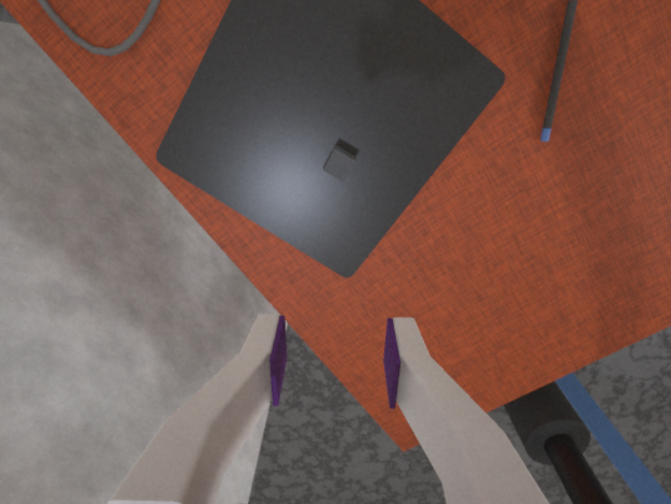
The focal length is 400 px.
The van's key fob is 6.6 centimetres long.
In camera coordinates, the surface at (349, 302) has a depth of 49.6 centimetres.
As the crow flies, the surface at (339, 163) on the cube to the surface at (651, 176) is 33.9 centimetres.
